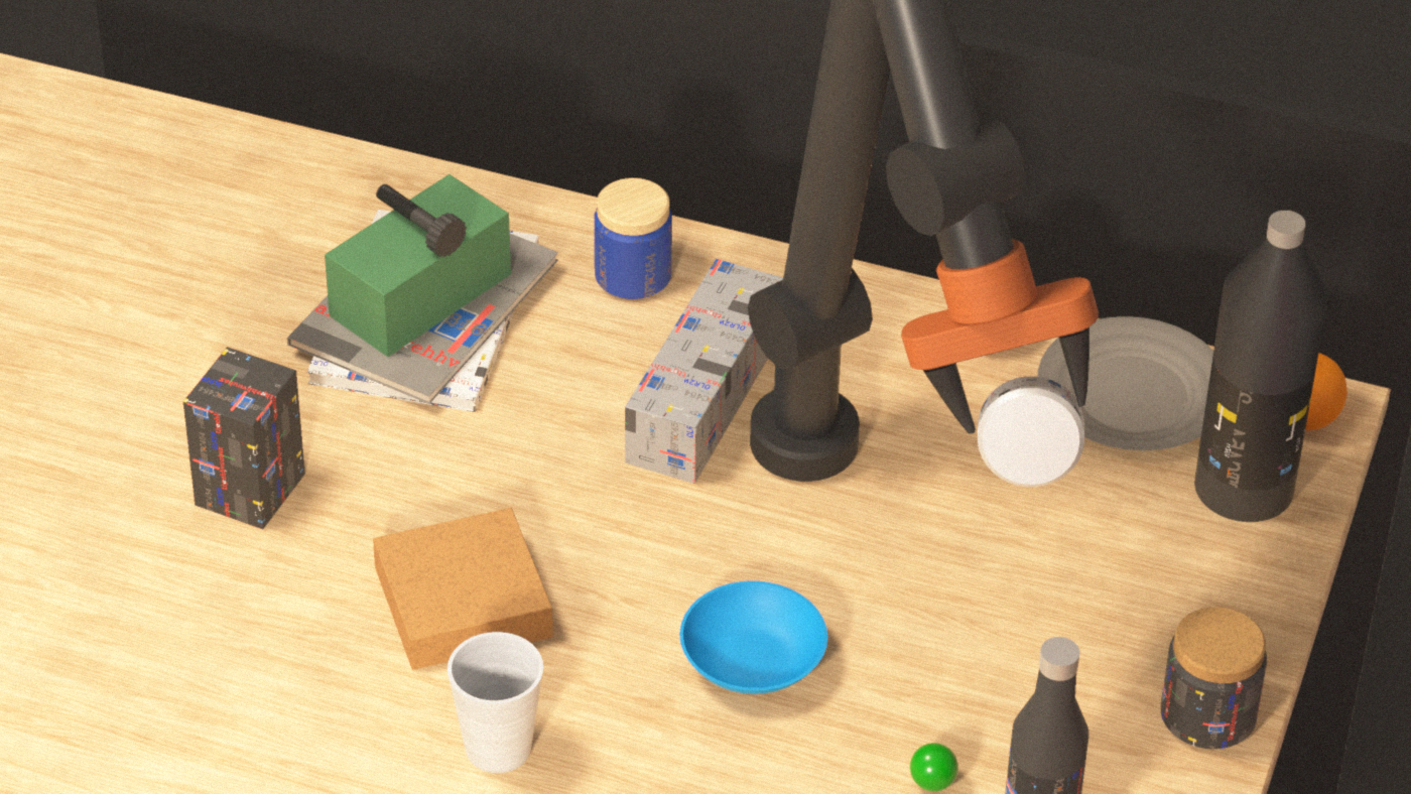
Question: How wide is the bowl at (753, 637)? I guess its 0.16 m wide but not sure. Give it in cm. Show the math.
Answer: Distance from the camera ~ 315.5 cm
Edges: (679, 637), (826, 637)
Size in the image = 826 - 679 = 147 px
Focal length ~ 3760 px
True size = distance from the camera * size in the image / focal length = 315.5 * 147 / 3760 = 12.3 cm
